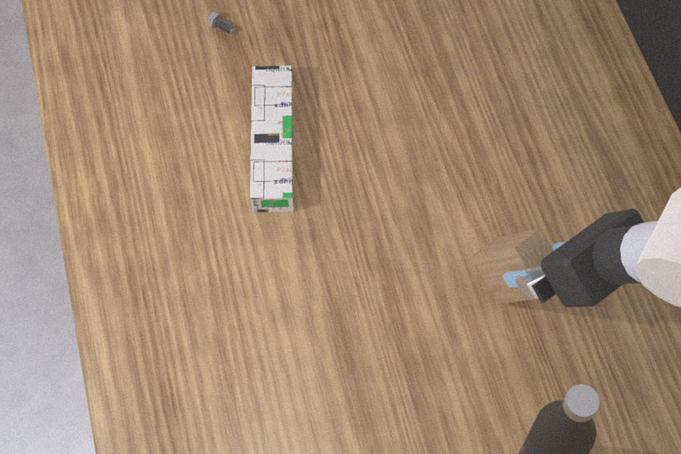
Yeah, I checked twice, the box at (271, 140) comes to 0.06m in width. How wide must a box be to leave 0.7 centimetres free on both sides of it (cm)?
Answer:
7.4
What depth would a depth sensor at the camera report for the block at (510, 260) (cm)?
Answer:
147
